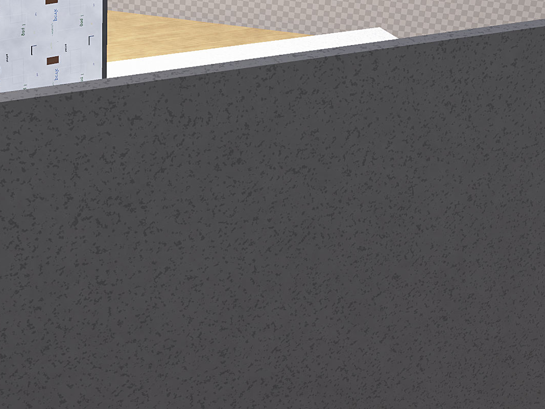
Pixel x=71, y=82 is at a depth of 1742 mm.
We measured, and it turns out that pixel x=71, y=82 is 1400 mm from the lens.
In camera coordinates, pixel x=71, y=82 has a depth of 1400 mm.
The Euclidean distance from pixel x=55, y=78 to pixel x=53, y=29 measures 63 mm.
